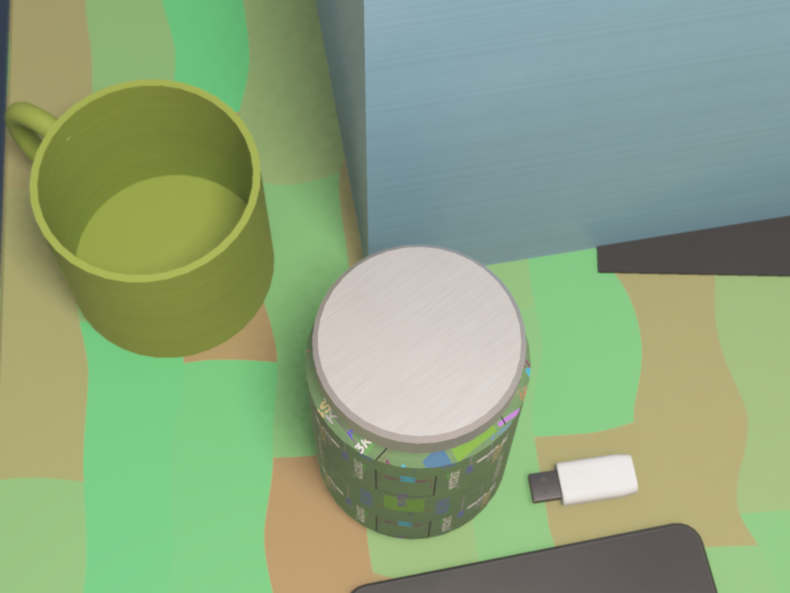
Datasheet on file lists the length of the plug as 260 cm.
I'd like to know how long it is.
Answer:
It looks closer to 4.4 cm, so I'd double-check that 260 cm.
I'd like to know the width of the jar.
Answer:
~7.8 cm
